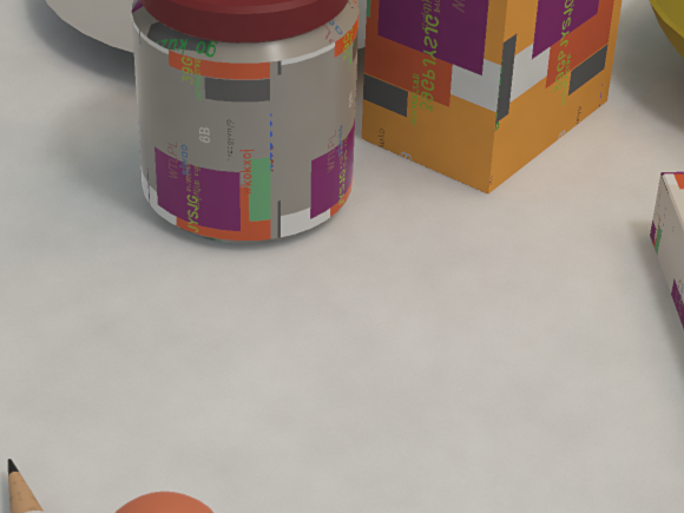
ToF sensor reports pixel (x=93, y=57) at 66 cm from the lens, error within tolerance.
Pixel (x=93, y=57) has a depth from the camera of 66 cm.
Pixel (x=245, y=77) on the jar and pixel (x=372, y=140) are 11.1 cm apart.
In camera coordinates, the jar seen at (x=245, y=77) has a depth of 50.8 cm.
